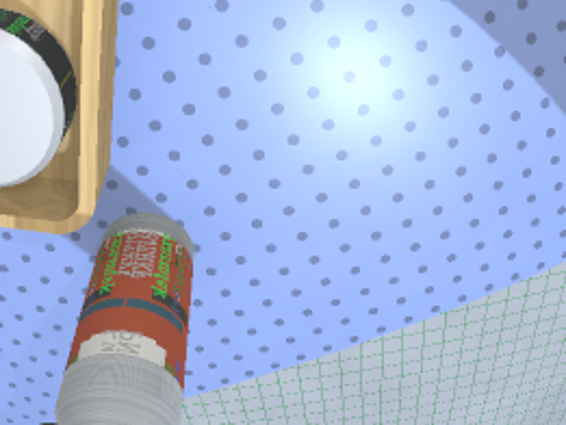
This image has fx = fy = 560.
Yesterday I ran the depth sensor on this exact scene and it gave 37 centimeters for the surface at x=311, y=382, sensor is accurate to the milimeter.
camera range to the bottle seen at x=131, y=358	20 centimeters
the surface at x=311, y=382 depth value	37 centimeters
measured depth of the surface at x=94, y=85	20 centimeters
